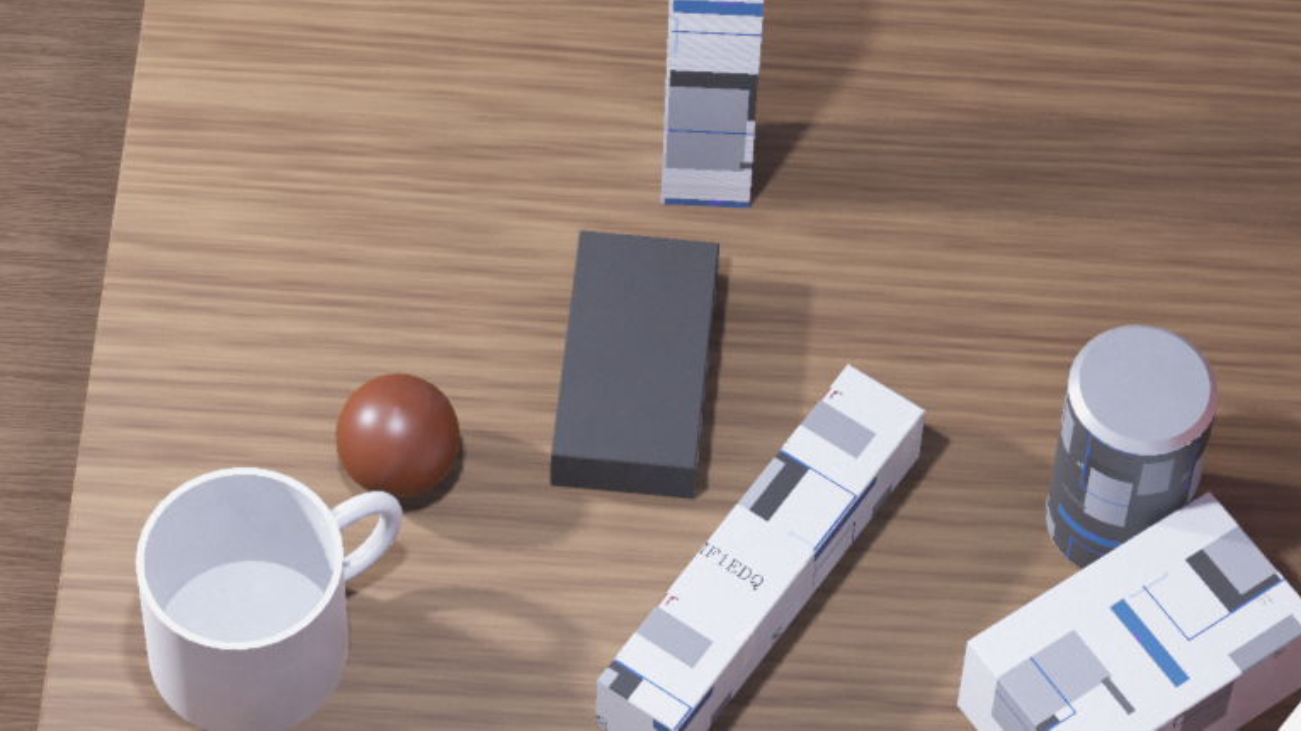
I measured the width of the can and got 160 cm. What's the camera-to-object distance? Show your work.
160 cm can't be right, so I'll go by the picture.
True span ≈ 6.4 cm
Edges: (1058, 436), (1202, 463)
Apparent span = sqrt((1202 - 1058)^2 + (463 - 436)^2) = 147 px
Focal length ≈ 4740 px
Distance = focal length * true span / apparent span = 4740 * 6.4 / 147 = 206.4 cm
